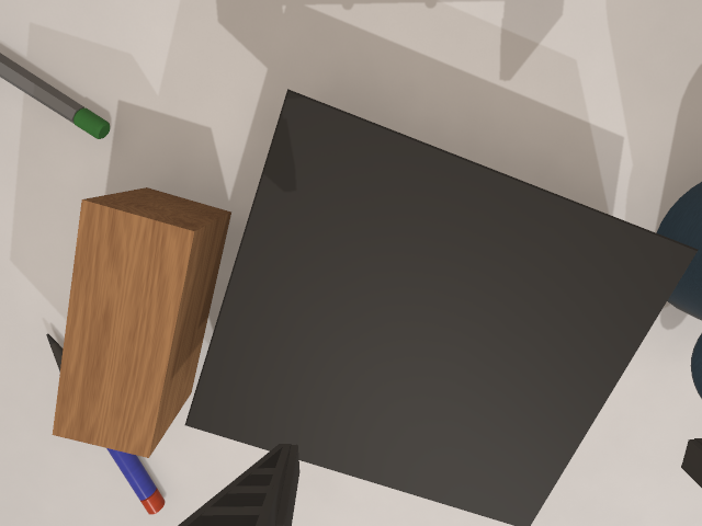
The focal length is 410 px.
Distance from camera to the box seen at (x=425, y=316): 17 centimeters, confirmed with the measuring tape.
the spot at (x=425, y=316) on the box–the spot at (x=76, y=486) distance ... 25.4 centimeters.
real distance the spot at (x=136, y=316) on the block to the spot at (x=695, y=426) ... 31.9 centimeters.
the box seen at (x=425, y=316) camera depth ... 17 centimeters.
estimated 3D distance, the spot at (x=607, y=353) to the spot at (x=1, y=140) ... 30.1 centimeters.
